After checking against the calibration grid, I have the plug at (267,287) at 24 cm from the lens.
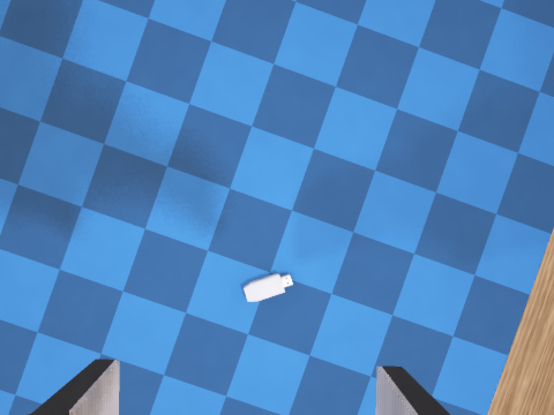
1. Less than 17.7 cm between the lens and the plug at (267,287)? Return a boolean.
false
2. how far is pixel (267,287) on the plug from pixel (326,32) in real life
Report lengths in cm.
about 13.7 cm
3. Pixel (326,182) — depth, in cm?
about 24.8 cm
